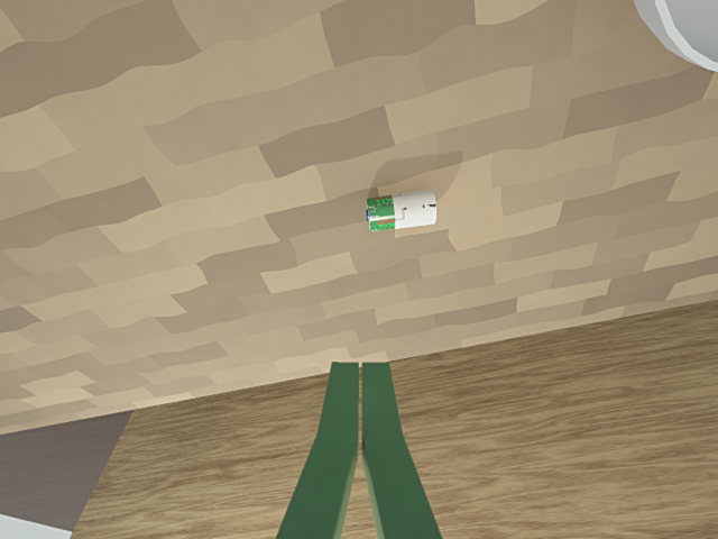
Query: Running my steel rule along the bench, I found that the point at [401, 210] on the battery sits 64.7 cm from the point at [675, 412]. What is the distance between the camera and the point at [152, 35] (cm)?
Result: 17.6
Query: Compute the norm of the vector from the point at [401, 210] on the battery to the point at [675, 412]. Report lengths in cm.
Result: 64.7
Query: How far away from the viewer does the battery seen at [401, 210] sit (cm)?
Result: 22.9
